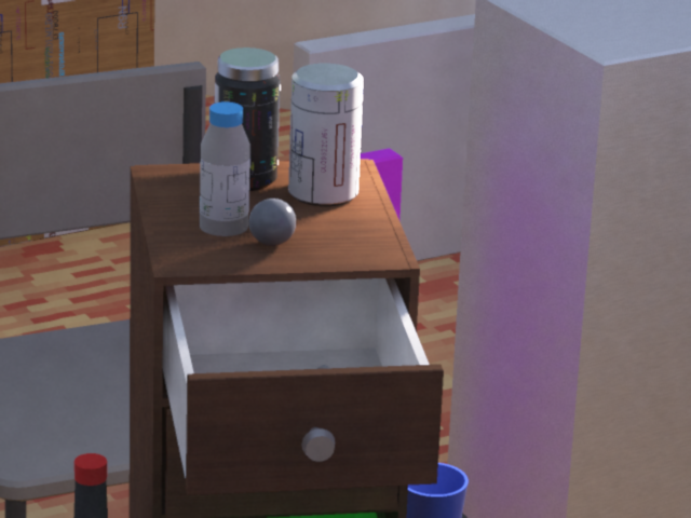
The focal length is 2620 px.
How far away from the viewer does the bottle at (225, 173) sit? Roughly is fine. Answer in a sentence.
The bottle at (225, 173) has a depth from the camera of 8ft.
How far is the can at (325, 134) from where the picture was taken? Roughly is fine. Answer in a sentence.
The can at (325, 134) has a depth from the camera of 8ft.
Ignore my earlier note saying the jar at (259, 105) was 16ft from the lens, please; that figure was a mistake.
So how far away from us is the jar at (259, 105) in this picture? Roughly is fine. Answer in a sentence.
Seen from the camera, the jar at (259, 105) lies at a depth of 8ft.
